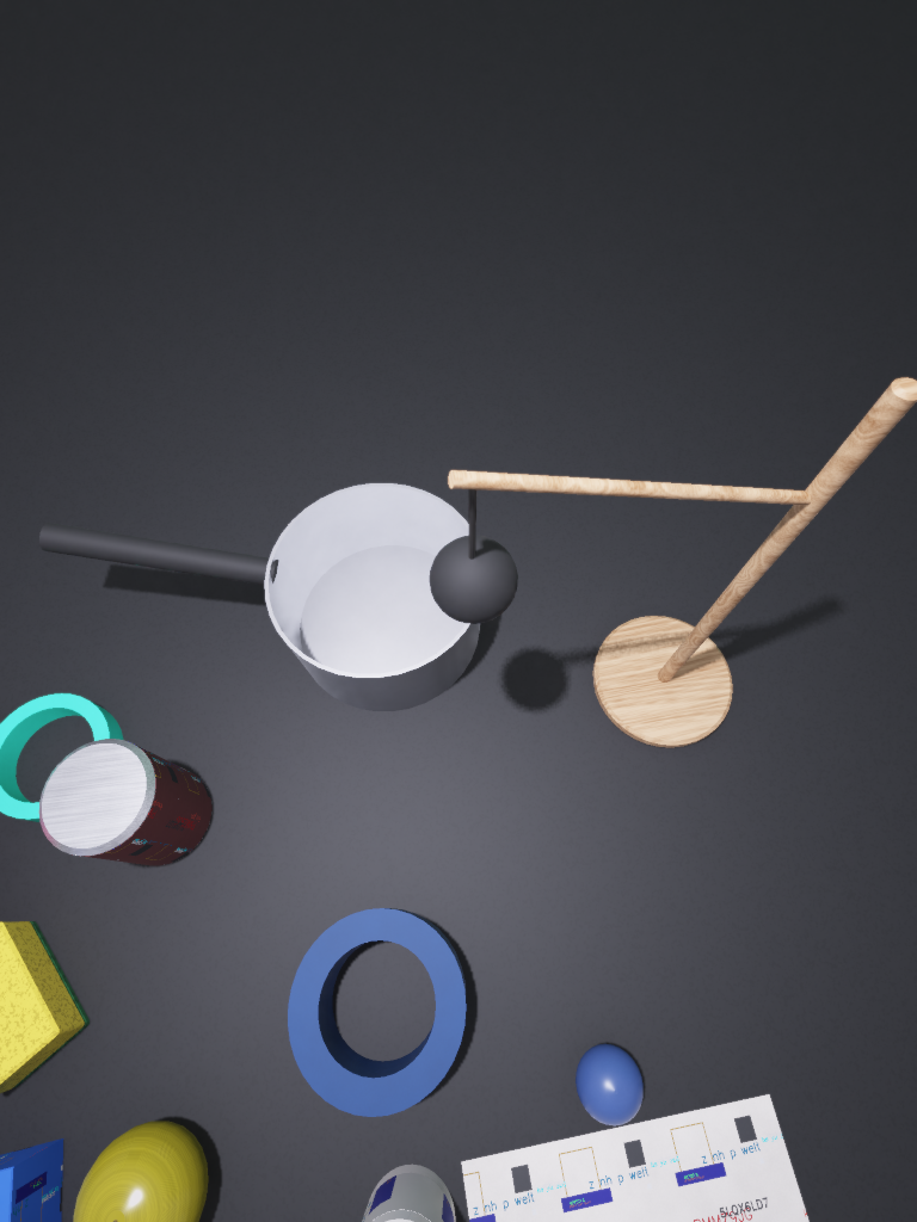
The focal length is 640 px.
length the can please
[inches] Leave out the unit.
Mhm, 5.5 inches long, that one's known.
5.5
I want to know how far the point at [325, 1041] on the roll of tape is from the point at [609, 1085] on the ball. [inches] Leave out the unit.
8.4
